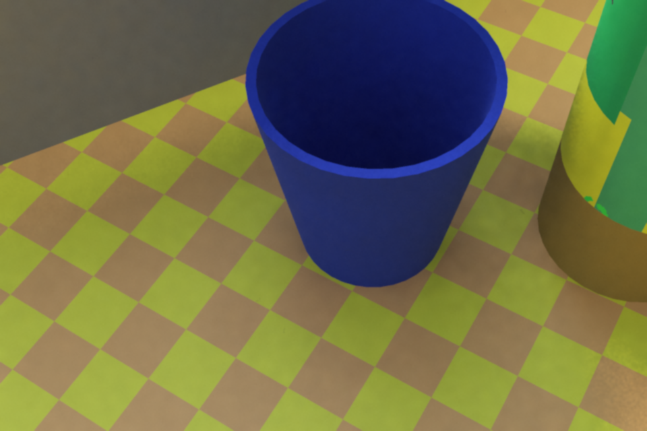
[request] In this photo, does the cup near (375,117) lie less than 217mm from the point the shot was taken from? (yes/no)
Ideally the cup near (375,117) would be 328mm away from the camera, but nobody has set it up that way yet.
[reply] No.
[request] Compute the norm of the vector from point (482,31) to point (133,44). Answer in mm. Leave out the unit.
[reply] 131
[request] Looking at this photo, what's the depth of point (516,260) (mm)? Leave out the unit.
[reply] 280
